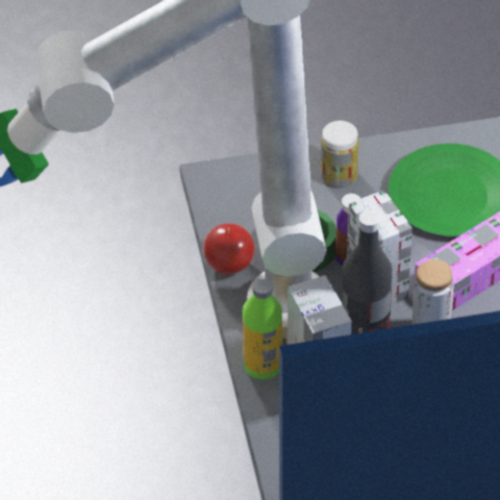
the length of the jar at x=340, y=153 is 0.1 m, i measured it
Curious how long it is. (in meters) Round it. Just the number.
0.1
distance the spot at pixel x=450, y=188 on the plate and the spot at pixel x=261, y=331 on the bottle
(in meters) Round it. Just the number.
0.5
